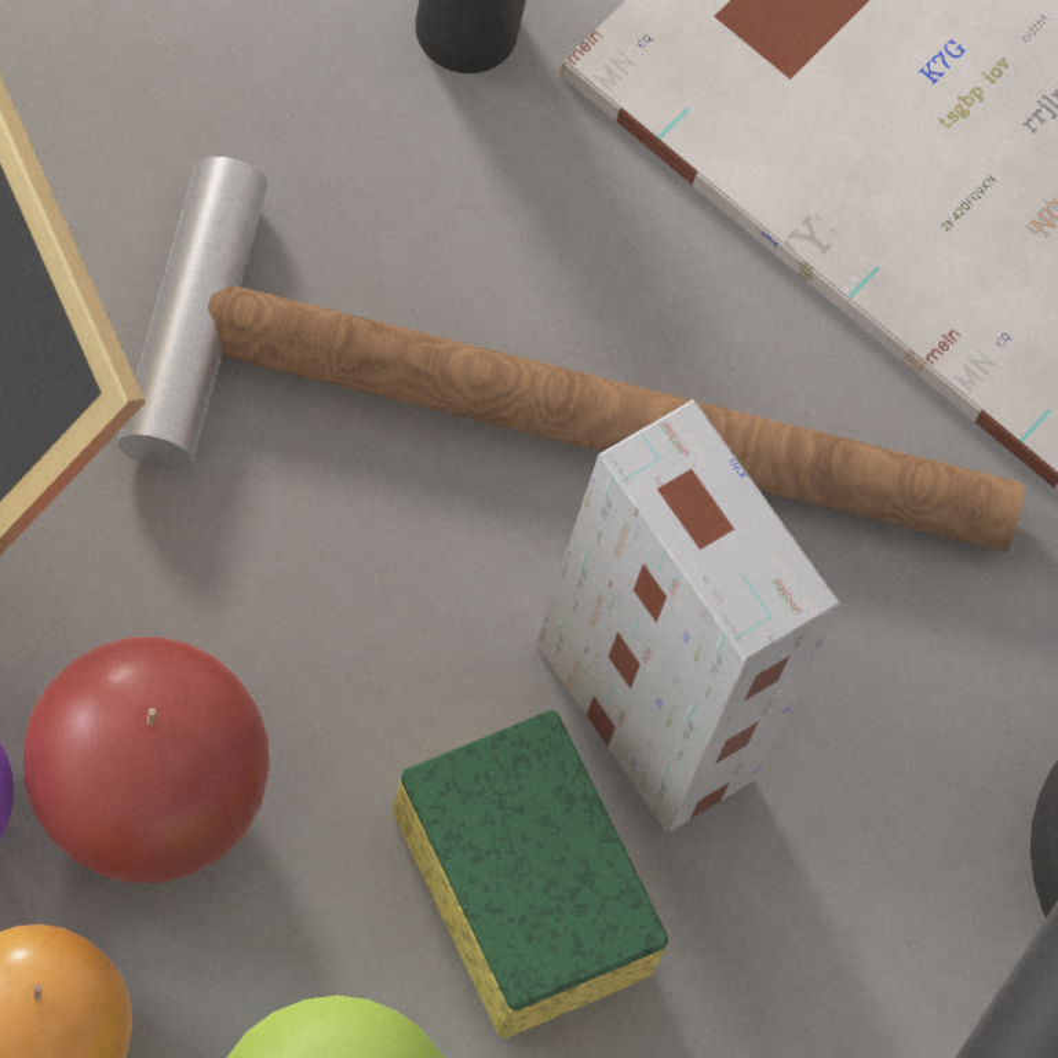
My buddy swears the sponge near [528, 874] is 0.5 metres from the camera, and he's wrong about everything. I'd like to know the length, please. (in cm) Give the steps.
Depth ≈ 158.5 cm
Opposite edges: (468, 744), (590, 1001)
Size in pixels = sqrt((590 - 468)^2 + (1001 - 744)^2) = 284 px
Focal length ≈ 4770 px
True size = depth * size in pixels / focal length = 158.5 * 284 / 4770 = 9.4 cm
